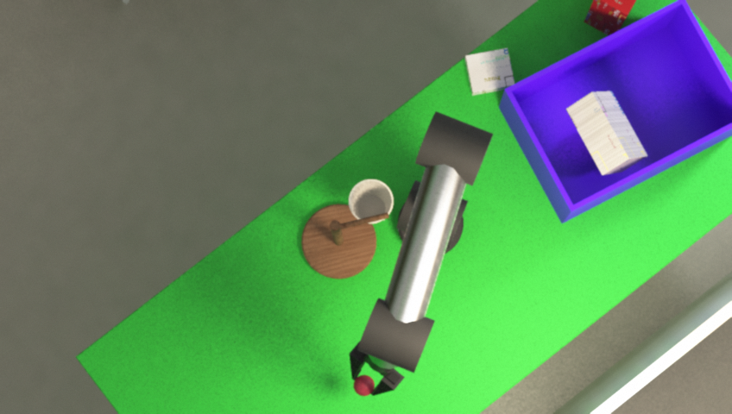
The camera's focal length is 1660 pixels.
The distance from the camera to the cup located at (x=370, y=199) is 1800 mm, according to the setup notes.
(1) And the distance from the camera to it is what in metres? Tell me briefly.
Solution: The camera is 1.8 m from the cup located at (x=370, y=199).
